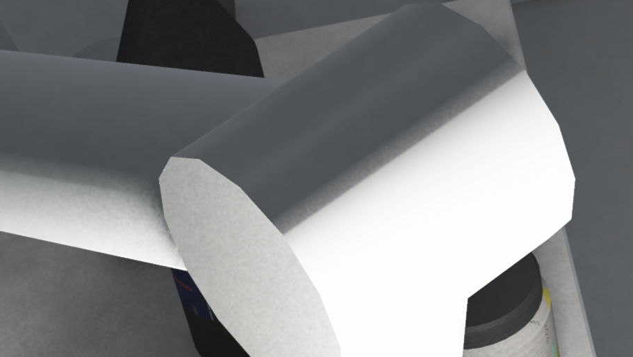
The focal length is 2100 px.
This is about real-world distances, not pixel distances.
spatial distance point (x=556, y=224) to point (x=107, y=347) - 559 mm
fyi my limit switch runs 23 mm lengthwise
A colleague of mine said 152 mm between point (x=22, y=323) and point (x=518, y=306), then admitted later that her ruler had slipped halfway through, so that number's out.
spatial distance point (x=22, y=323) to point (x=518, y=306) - 345 mm
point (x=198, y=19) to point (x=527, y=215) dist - 402 mm
